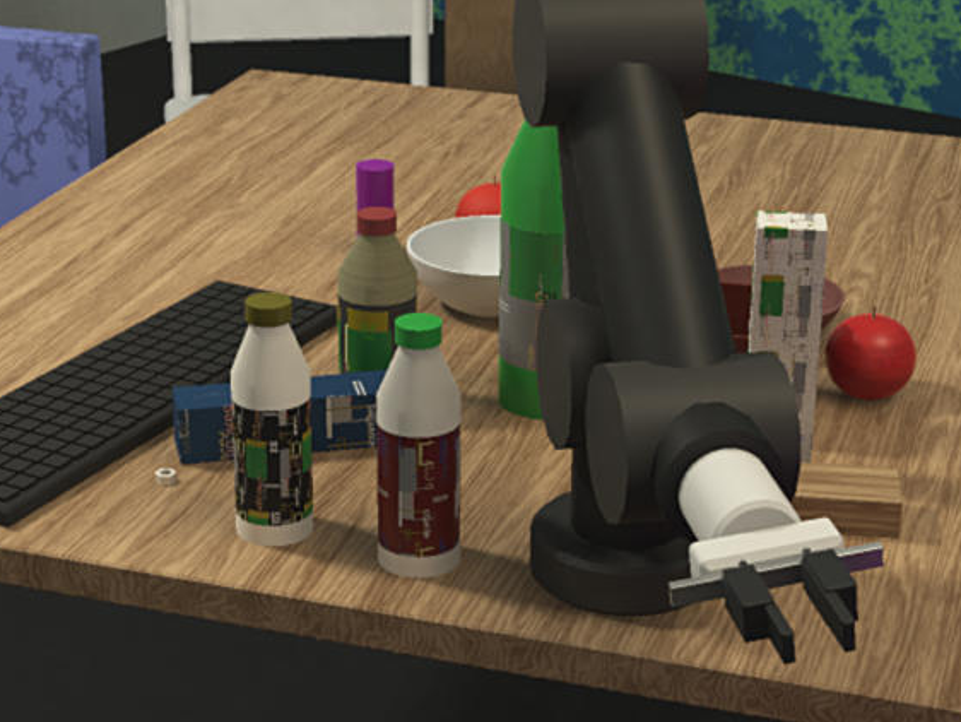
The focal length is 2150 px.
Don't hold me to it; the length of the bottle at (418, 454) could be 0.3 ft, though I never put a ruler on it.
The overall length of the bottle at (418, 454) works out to 0.6 ft.
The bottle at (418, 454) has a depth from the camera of 4.5 ft.
